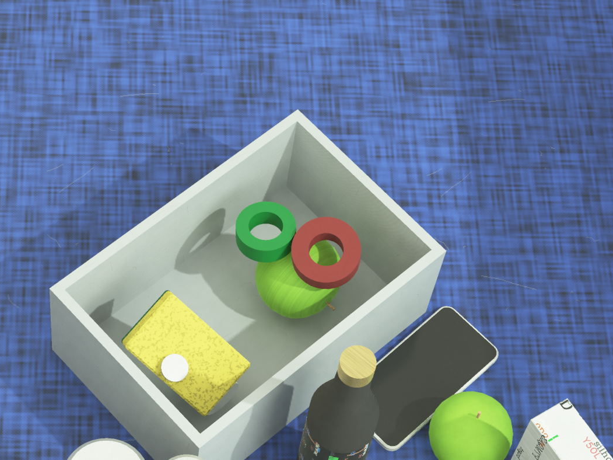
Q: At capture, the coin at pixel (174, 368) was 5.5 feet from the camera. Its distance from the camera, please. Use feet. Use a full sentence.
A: The coin at pixel (174, 368) has a depth from the camera of 5.5 feet.
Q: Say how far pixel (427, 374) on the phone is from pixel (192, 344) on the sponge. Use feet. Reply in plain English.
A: Straight-line distance, pixel (427, 374) on the phone to pixel (192, 344) on the sponge: 0.8 feet.
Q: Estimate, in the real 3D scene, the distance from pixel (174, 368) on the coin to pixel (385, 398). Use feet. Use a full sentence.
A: Between pixel (174, 368) on the coin and pixel (385, 398), the distance is 0.7 feet.
